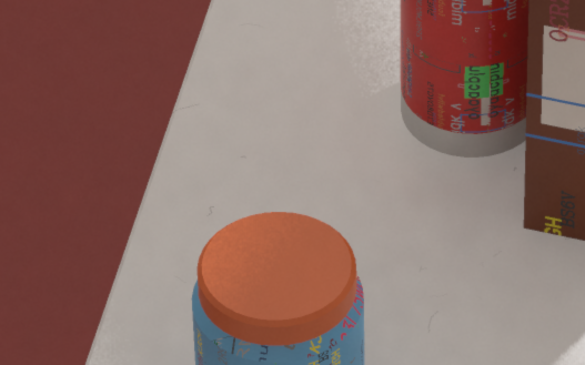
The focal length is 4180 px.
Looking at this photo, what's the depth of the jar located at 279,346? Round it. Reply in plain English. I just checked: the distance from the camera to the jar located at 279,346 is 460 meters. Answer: 460 meters can't be right. It looks like about 1.7 meters.
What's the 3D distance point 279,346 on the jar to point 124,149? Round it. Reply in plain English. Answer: I get 1.2 meters.
